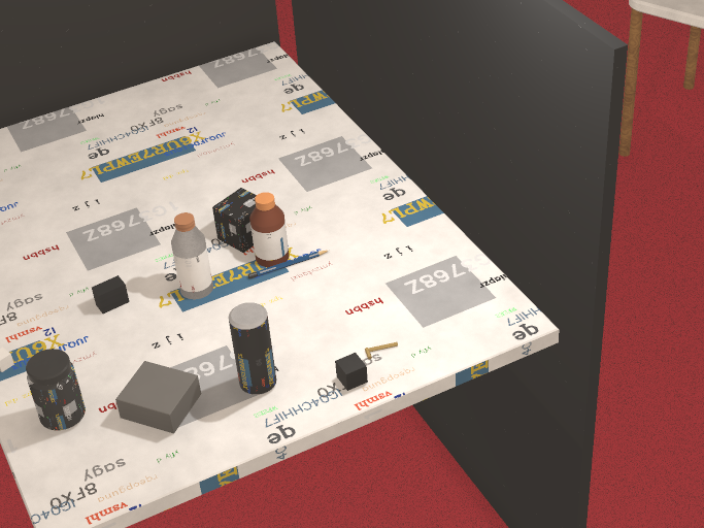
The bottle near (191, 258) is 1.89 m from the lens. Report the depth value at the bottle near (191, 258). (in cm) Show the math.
Depth: about 189.0 cm (from the question)
No estimate is needed, so the answer is 189.0 cm.
